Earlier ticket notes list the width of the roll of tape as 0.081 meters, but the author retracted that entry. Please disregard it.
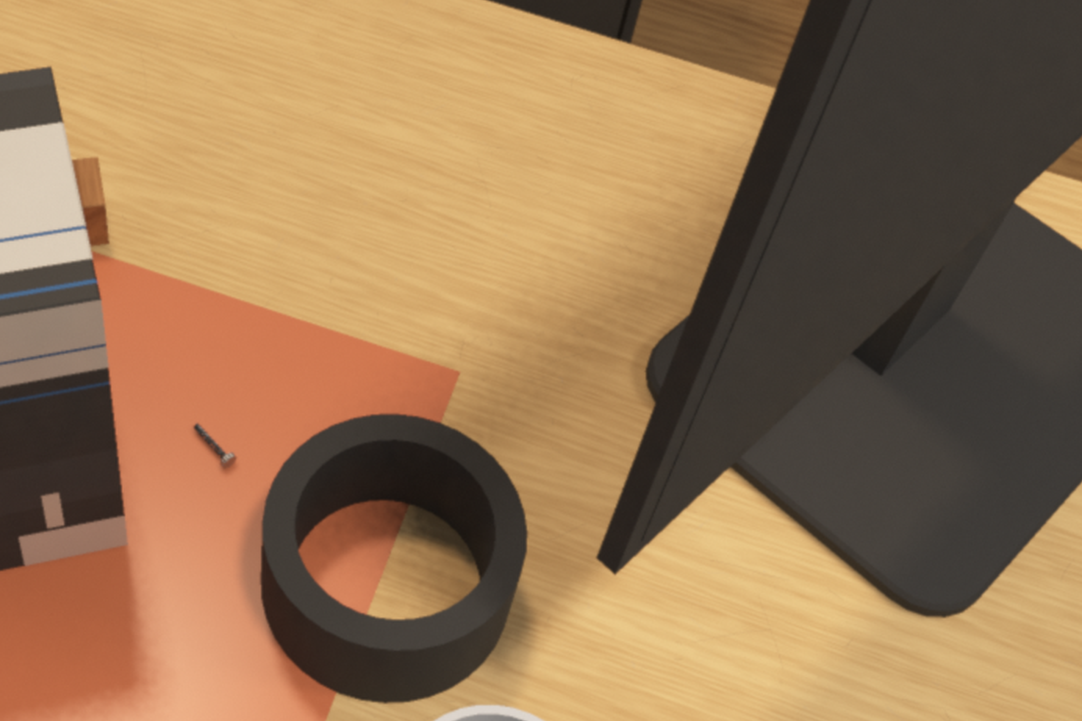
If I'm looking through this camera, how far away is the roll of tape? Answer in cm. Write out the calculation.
Real size ≈ 9.8 cm
Edges: (261, 558), (524, 558)
Apparent size = 524 − 261 = 263 px
Focal length ≈ 1620 px
Depth = focal length × real size ÷ apparent size = 1620 × 9.8 ÷ 263 = 60.4 cm
